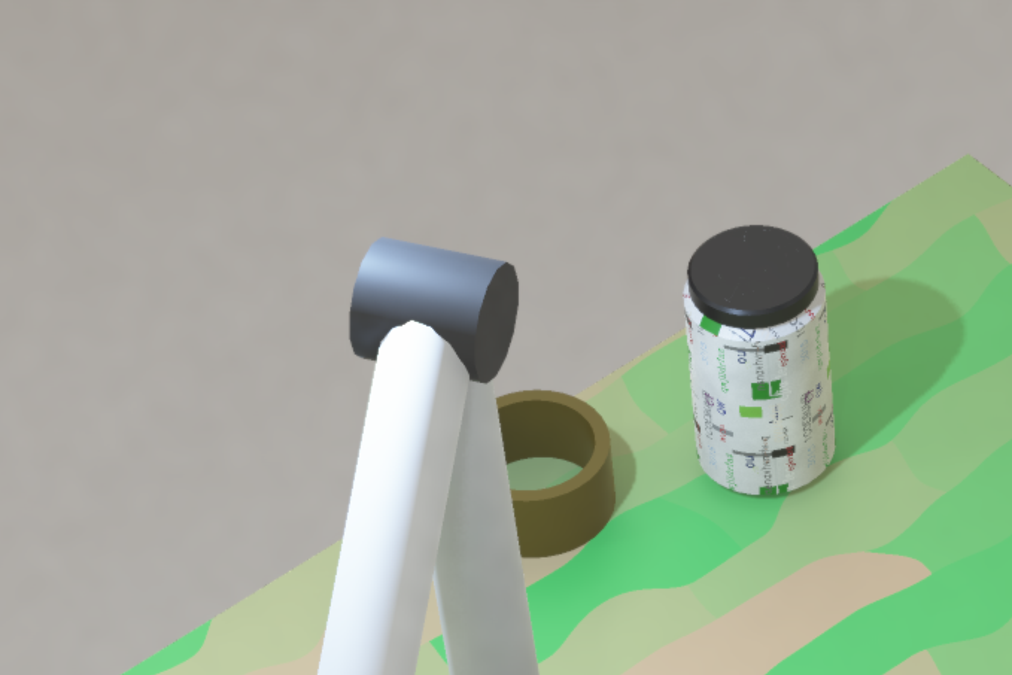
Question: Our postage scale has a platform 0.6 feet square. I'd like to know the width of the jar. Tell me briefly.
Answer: The physical width of the jar comes out to 0.3 feet.

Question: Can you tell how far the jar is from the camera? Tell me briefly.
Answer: The distance between the lens and the jar is 13.8 feet.

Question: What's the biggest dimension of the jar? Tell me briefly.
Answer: Along its longest axis, the jar measures 0.5 feet.

